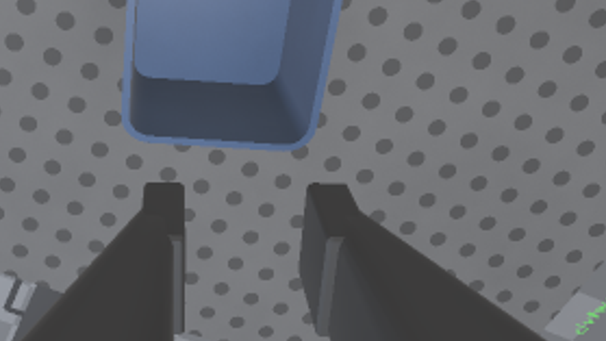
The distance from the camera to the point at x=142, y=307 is 61 millimetres.
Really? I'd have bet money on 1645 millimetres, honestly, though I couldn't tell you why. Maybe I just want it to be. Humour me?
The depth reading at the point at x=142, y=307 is 61 millimetres.
